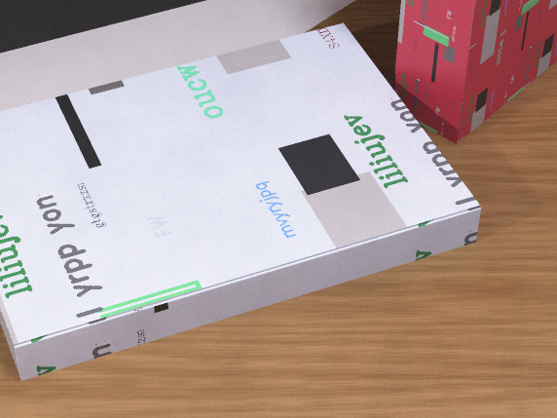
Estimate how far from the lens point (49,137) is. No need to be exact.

0.58 metres.

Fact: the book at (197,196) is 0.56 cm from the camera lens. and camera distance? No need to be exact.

That 0.56 cm doesn't fit this picture. I'd estimate 0.56 metres.

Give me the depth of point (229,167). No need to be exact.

Somewhere near 0.57 metres.

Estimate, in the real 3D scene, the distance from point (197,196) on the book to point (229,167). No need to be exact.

It comes to 0.02 metres.

